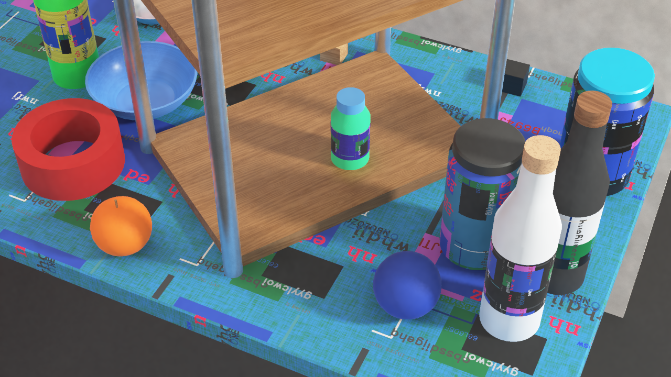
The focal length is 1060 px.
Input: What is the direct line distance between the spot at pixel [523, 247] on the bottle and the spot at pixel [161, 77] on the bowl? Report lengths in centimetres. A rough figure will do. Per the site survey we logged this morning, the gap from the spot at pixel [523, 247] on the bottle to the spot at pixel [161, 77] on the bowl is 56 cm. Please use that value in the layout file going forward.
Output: 56 cm
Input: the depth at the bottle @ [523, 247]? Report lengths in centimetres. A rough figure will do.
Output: 93 cm
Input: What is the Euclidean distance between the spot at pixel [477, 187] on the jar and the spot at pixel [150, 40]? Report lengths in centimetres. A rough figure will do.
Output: 55 cm
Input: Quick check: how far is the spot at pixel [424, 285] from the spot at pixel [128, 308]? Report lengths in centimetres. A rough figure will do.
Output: 107 cm
